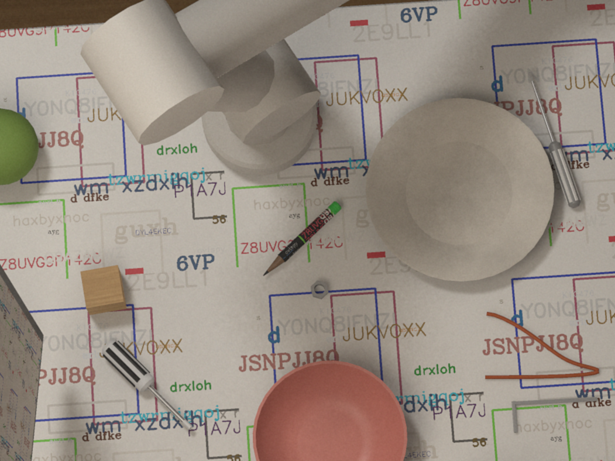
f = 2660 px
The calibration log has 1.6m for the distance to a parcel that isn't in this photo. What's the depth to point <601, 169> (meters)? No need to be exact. 2.7m
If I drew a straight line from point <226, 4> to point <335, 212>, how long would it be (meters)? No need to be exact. 0.4m
